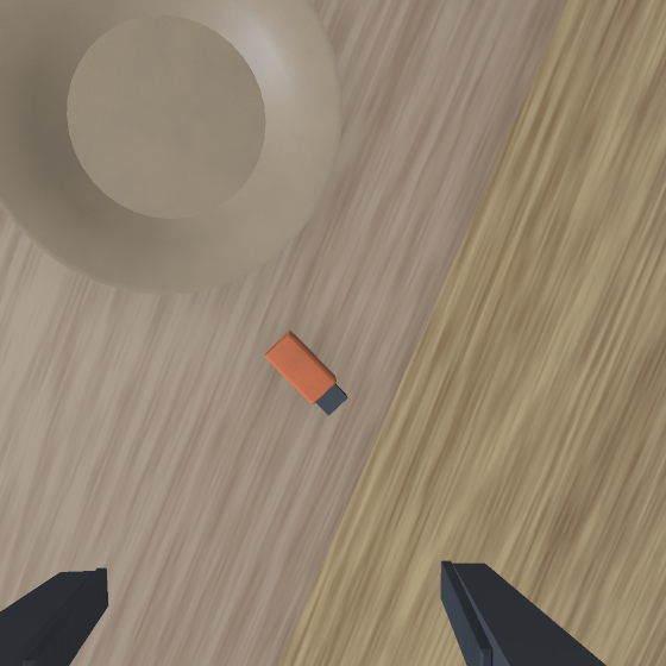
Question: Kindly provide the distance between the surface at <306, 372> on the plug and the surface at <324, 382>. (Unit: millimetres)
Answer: 10 mm

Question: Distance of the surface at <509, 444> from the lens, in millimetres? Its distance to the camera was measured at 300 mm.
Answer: 300 mm

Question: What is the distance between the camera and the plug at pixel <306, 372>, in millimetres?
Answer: 269 mm

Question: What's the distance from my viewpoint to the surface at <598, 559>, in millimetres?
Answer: 313 mm

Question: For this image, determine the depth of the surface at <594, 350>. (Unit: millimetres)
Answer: 296 mm

